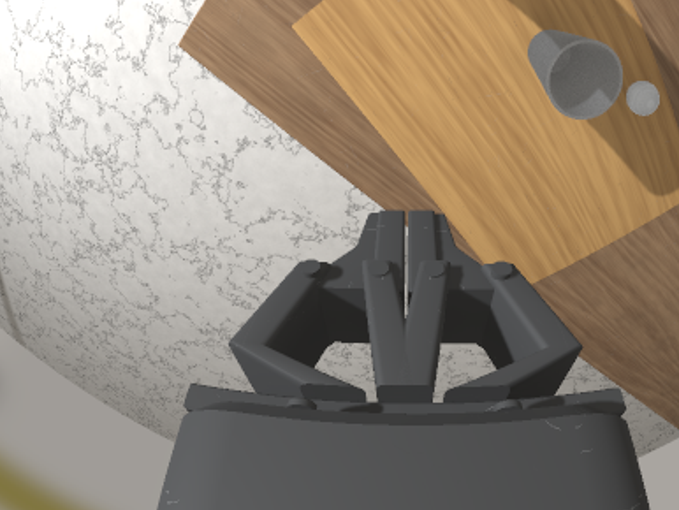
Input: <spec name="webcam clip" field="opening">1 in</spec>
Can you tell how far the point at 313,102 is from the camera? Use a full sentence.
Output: The camera sees the point at 313,102 at a depth of 17 in.
